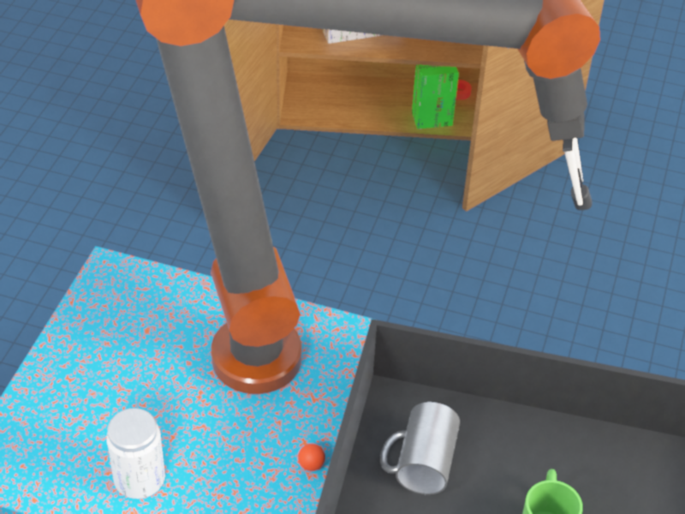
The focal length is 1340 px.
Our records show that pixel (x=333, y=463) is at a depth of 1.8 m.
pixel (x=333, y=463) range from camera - 1.8 m
